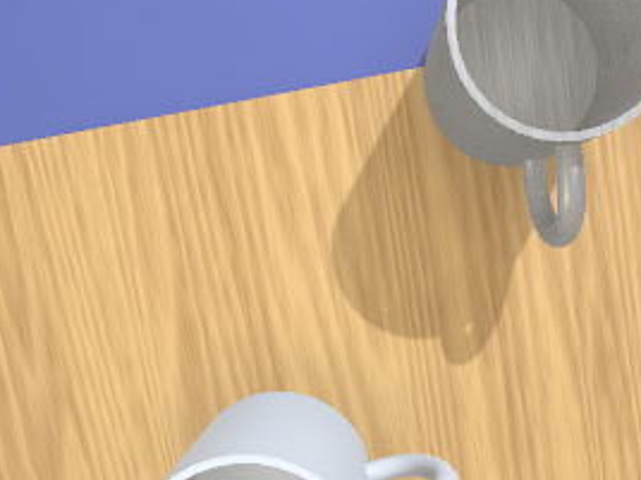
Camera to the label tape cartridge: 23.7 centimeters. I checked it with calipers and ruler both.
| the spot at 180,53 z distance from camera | 34.4 centimeters |
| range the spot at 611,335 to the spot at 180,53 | 23.7 centimeters |
